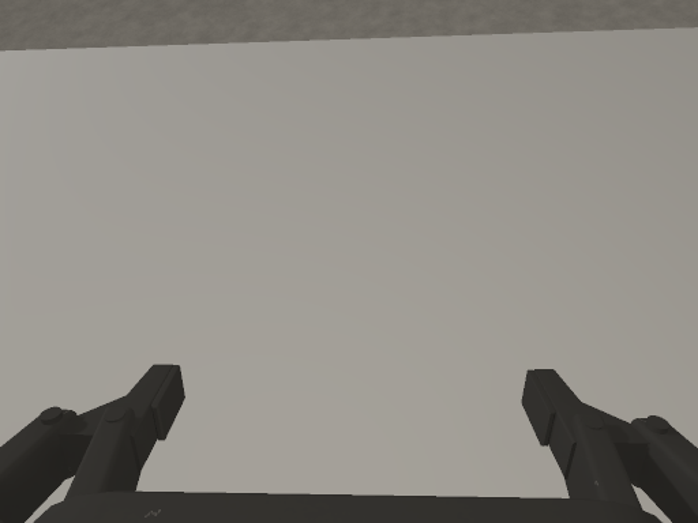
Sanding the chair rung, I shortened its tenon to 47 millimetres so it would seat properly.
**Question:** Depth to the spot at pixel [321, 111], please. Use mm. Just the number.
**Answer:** 264

